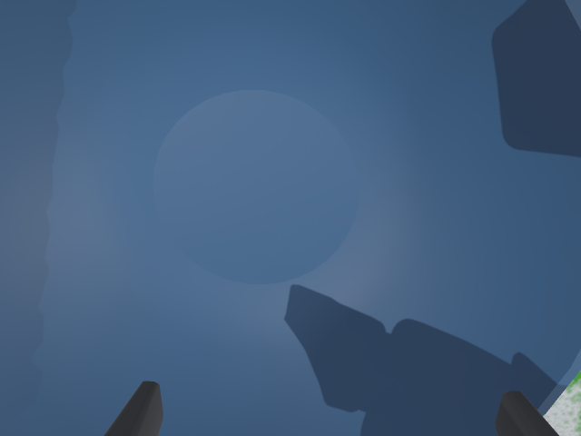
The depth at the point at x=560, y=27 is 0.091 m.
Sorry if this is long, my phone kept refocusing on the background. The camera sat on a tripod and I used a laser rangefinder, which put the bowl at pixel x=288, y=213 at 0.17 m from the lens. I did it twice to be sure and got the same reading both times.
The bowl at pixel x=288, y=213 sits 0.17 m from the camera.
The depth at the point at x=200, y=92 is 0.152 m.
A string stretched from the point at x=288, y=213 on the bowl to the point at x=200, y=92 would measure 0.054 m.
